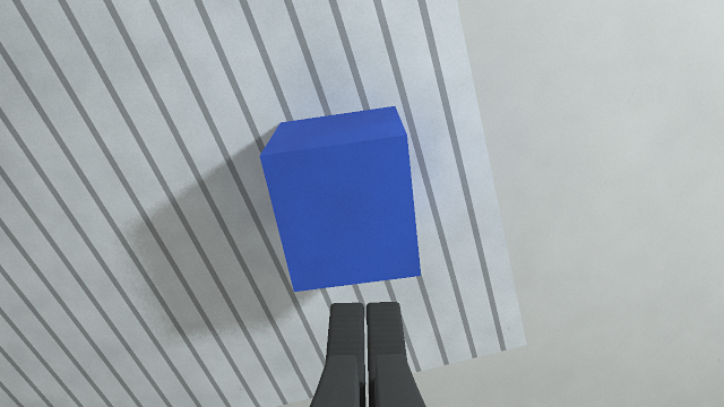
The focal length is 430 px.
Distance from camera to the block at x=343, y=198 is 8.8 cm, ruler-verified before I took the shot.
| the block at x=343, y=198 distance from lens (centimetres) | 8.8 |
